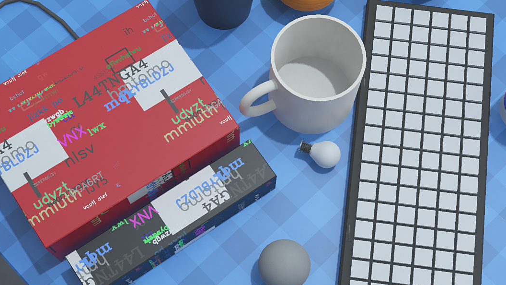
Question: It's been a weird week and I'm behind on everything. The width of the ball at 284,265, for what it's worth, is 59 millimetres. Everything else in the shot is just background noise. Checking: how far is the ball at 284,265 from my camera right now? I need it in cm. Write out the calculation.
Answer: Real size: about 5.9 cm (from the question)
Edge pixels: (265, 246), (302, 283)
Size in pixels = sqrt((302 - 265)^2 + (283 - 246)^2) = 52 px
Focal length: about 730 px
Distance = focal length * real size / size in pixels = 730 * 5.9 / 52 = 82.8 cm
